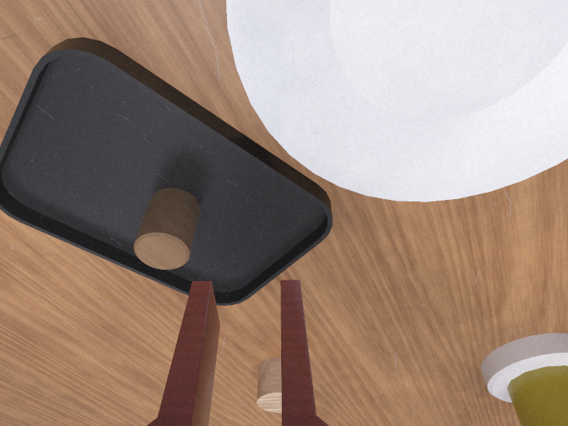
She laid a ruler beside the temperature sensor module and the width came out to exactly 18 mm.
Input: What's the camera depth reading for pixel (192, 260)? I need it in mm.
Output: 269
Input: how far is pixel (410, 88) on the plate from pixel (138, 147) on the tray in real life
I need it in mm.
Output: 135
